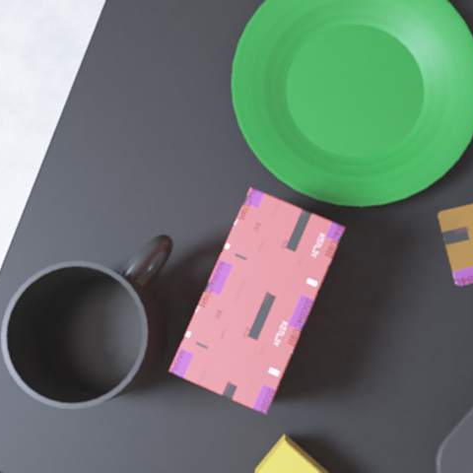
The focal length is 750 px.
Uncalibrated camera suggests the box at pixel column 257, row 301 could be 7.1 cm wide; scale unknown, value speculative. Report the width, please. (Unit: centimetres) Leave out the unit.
6.2

